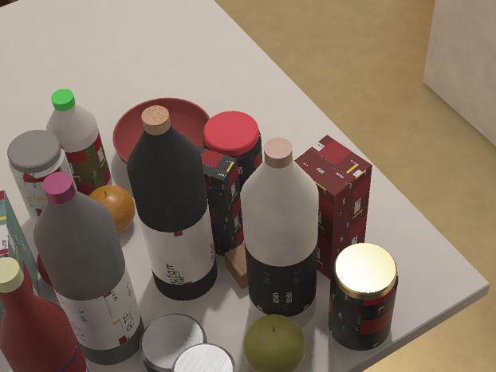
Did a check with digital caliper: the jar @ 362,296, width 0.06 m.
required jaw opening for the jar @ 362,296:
0.06 m.
